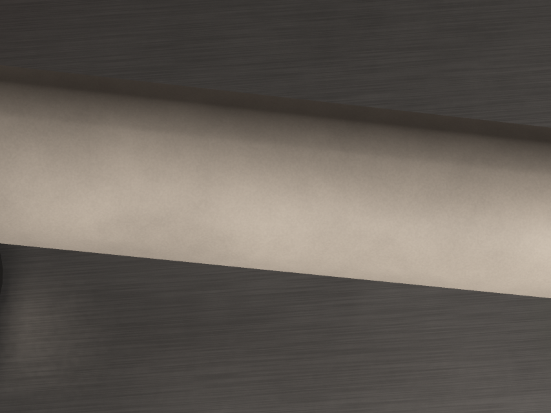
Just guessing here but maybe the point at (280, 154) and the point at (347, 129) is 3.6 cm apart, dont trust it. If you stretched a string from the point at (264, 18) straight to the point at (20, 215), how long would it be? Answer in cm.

Roughly 57.2 cm

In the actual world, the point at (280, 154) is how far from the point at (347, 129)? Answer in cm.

Roughly 2.9 cm

